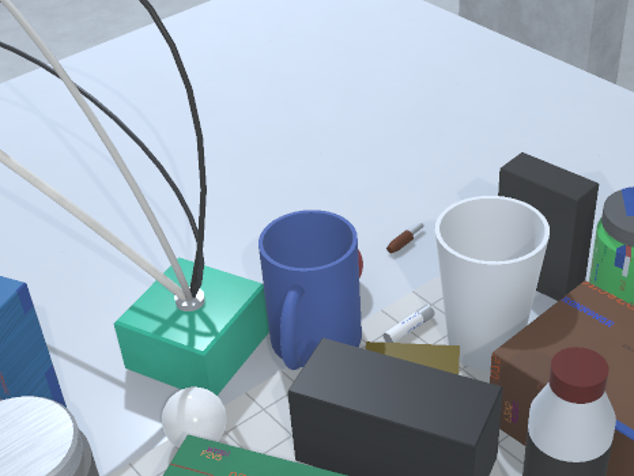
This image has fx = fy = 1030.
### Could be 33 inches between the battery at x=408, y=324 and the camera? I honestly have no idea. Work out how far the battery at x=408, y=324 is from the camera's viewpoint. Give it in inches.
29.6 inches

